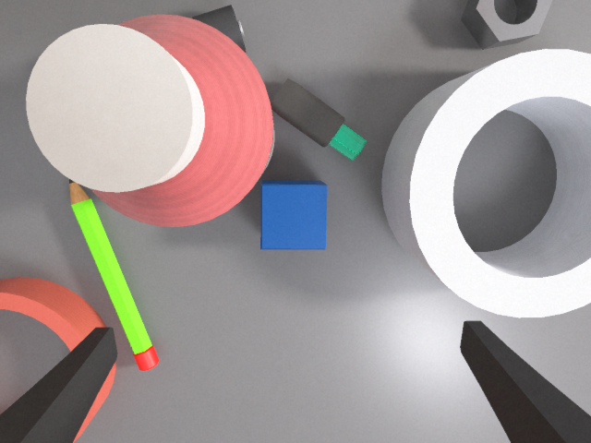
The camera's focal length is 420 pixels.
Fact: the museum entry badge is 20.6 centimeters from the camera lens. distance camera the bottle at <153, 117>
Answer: 7.8 centimeters
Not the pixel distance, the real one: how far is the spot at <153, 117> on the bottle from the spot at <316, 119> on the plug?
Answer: 13.1 centimeters
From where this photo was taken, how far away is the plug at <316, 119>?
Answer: 20.1 centimeters
